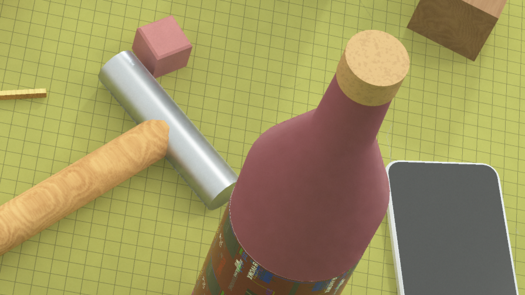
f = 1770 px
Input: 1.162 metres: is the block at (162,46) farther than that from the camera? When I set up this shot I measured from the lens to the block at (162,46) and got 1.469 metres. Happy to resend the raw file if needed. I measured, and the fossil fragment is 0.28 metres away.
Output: Yes
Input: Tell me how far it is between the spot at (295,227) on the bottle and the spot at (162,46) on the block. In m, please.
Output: Around 0.367 metres
